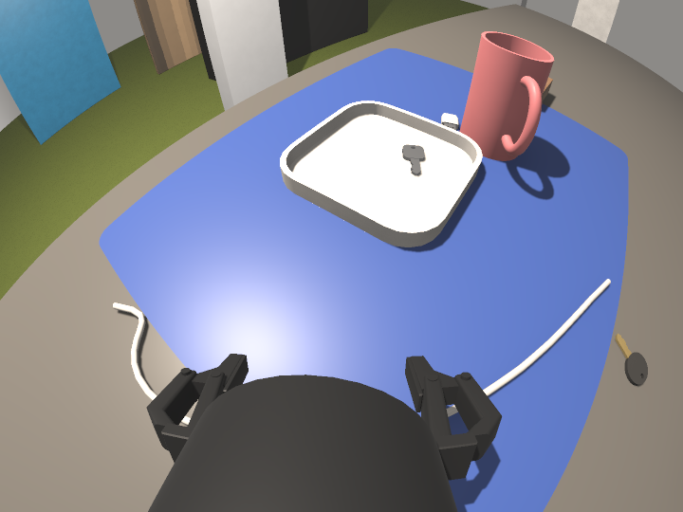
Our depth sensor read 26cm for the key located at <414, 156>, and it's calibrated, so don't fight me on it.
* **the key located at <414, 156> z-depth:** 26cm
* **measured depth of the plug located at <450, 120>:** 29cm
